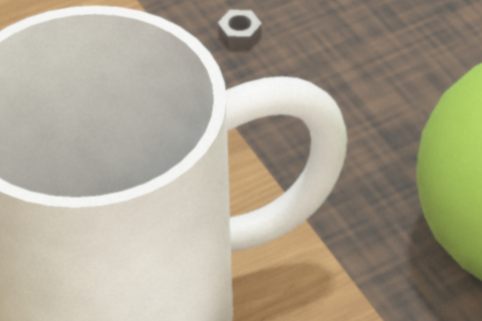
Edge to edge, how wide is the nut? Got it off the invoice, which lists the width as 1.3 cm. In reality, the nut is 1.3 cm wide.
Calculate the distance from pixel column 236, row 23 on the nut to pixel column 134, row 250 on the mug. The distance from pixel column 236, row 23 on the nut to pixel column 134, row 250 on the mug is 15.6 cm.
